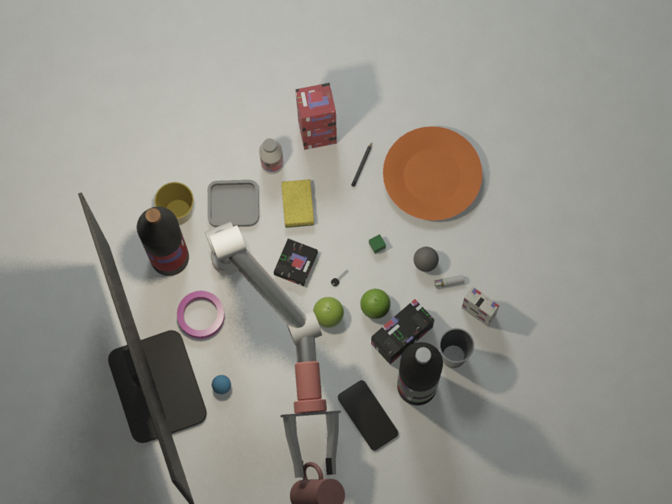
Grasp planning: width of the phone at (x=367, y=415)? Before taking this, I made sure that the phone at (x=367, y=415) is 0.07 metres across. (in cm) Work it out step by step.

Physical size = 7.0 cm (from the question)
There's nothing to calculate: the width is 7.0 cm.
